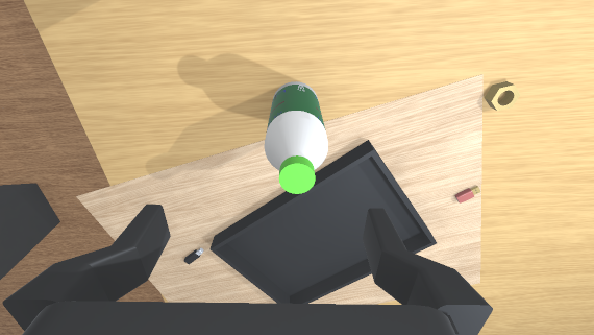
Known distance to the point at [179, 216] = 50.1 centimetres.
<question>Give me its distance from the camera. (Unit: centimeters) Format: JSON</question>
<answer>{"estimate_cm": 50.1}</answer>
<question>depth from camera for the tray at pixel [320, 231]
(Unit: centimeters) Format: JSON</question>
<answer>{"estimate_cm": 51.8}</answer>
